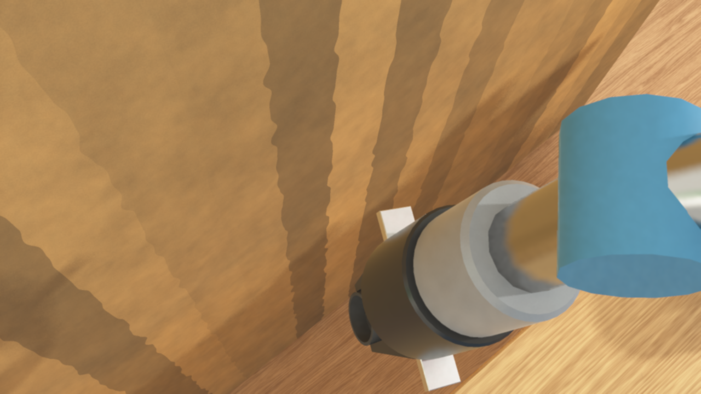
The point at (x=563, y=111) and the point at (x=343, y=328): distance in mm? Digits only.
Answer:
572
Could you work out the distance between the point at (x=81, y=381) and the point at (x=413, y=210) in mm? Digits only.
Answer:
584
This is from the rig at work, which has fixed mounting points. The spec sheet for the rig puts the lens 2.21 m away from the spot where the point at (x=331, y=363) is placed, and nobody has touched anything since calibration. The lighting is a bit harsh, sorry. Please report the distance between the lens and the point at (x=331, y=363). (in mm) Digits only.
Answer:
2210
